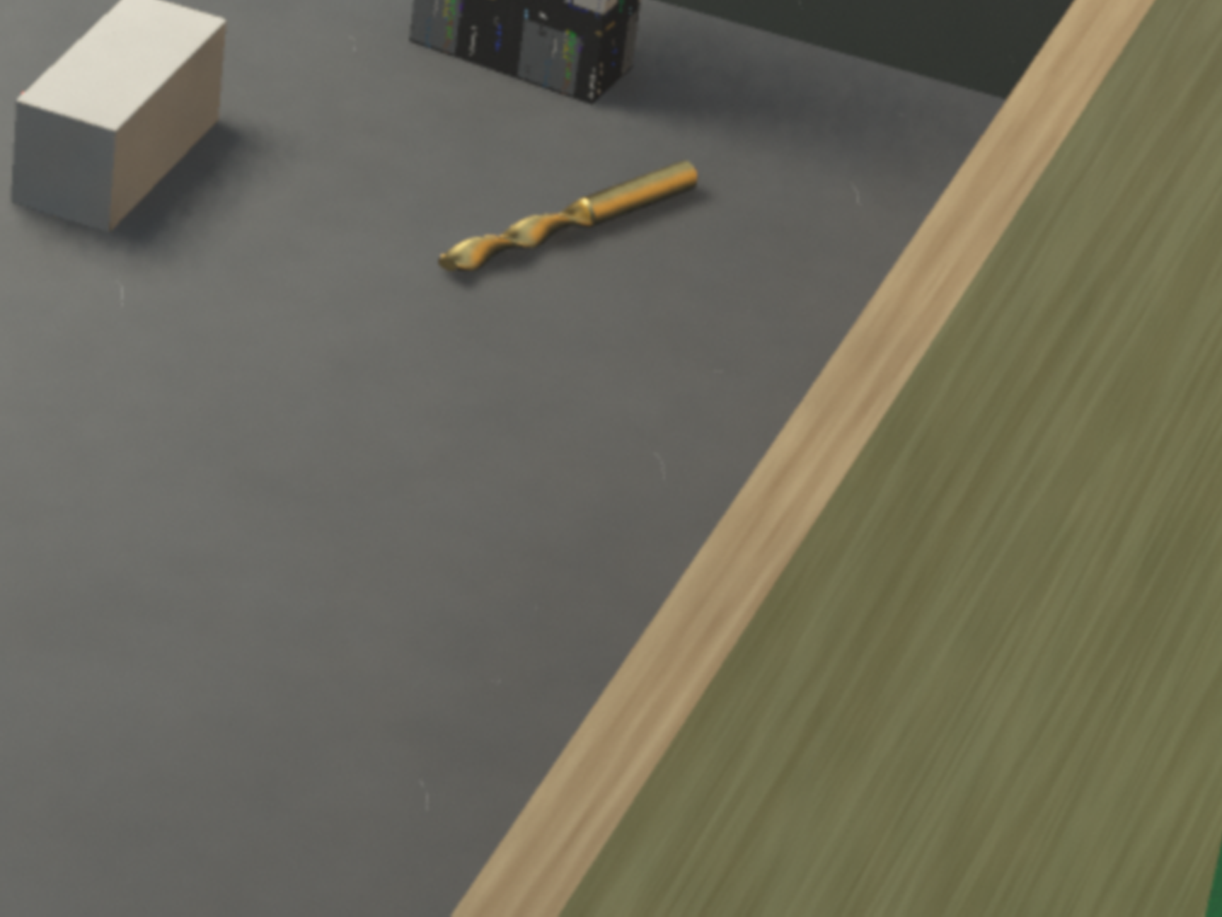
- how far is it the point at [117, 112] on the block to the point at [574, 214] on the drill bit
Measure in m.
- 0.19 m.
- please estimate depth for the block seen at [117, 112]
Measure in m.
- 1.91 m.
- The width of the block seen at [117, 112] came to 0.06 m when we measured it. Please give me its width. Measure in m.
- 0.06 m.
